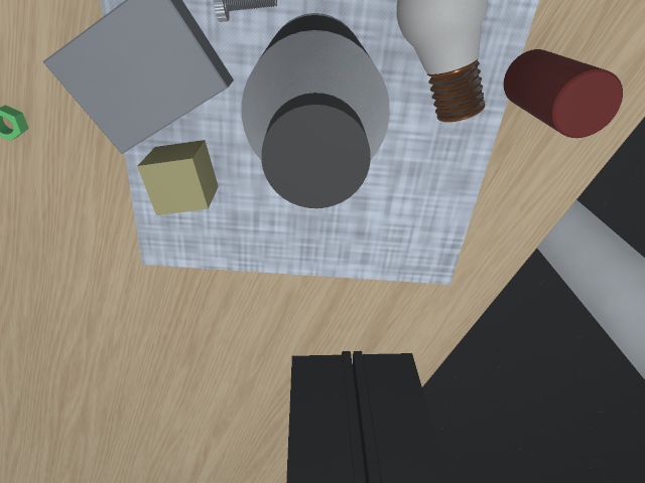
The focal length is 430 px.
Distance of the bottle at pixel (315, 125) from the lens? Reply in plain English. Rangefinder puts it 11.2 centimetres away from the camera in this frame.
The bottle at pixel (315, 125) sits 11.2 centimetres from the camera.

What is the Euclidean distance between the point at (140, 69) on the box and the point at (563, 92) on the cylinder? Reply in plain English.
Straight-line distance, the point at (140, 69) on the box to the point at (563, 92) on the cylinder: 20 centimetres.

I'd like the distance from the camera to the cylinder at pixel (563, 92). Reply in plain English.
The camera sees the cylinder at pixel (563, 92) at a depth of 18.6 centimetres.

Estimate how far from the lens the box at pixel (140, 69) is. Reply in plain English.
The z-distance from the camera to the box at pixel (140, 69) is 21.6 centimetres.

